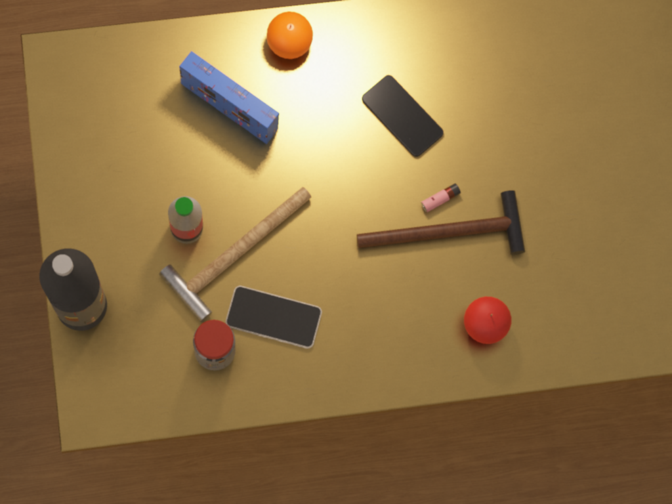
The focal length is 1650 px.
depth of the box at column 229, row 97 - 2.82 m
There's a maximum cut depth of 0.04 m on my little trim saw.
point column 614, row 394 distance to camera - 3.47 m
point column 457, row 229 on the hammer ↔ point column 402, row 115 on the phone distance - 0.23 m
